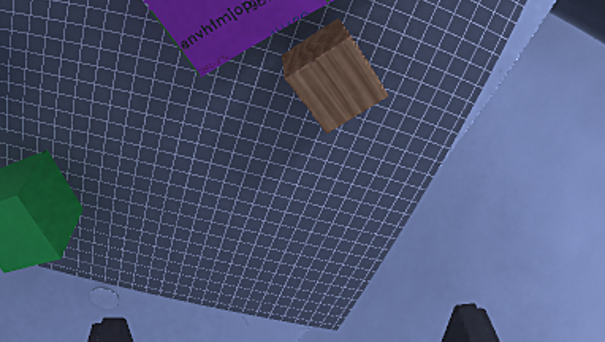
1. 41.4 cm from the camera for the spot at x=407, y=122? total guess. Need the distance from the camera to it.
22.9 cm
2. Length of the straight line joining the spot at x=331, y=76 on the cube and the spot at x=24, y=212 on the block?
15 cm
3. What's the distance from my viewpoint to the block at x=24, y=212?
19.1 cm
